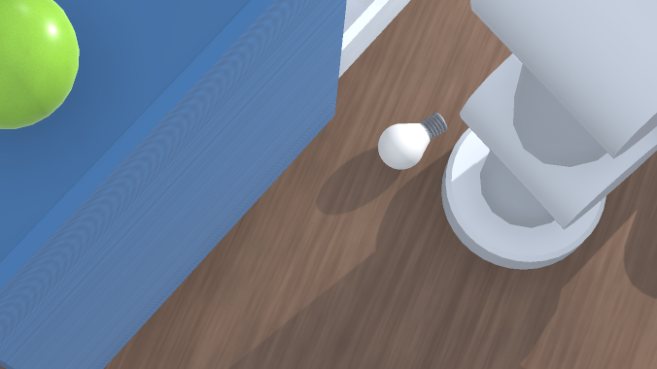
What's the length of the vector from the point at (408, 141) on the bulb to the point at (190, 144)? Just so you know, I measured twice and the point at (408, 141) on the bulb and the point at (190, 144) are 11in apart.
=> 11in
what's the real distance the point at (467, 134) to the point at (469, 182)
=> around 1.5in
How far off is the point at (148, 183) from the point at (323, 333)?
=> around 11.5in
